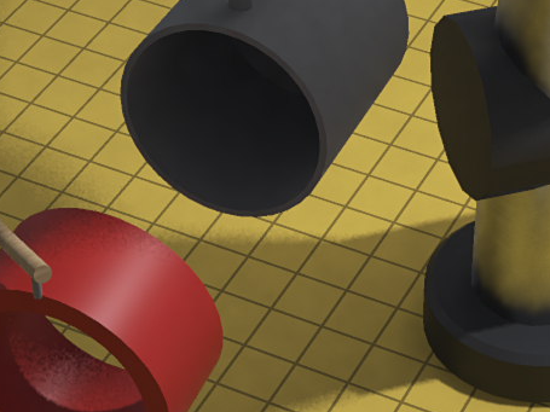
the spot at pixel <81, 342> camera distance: 1002 mm.
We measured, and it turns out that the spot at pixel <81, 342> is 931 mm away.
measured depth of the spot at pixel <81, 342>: 931 mm.
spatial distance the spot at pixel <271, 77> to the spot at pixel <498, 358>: 184 mm.
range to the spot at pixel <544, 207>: 836 mm.
